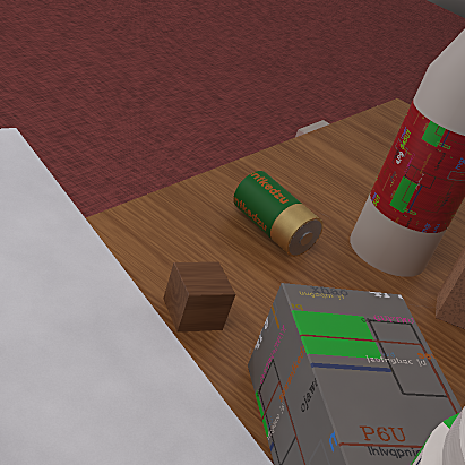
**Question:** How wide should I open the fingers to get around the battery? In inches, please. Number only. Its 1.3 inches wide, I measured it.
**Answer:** 1.3

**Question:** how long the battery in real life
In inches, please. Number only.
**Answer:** 2.8

